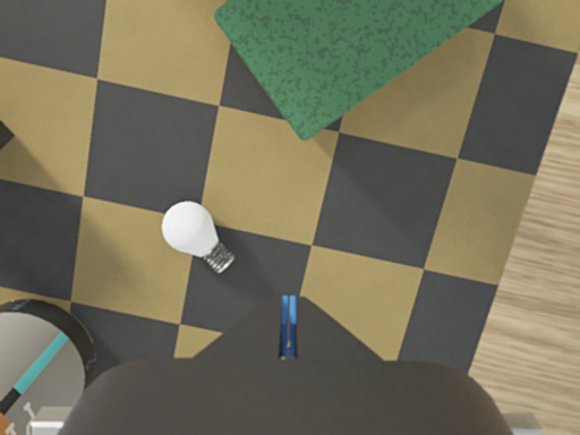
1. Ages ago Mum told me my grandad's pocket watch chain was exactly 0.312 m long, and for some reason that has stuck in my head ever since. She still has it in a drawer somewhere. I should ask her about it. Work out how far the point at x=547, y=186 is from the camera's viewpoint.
approx. 1.225 m
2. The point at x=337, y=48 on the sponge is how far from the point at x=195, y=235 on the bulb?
approx. 0.107 m
